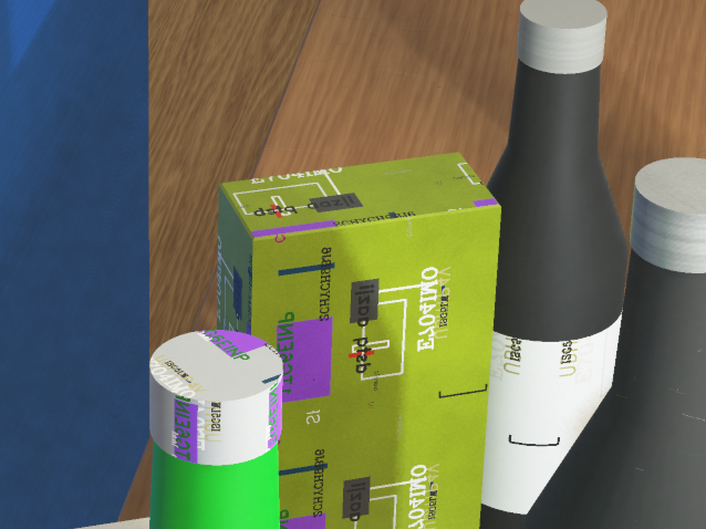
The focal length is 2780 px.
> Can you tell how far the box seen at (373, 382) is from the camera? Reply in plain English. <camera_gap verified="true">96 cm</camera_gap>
The camera is separated from the box seen at (373, 382) by 96 cm.
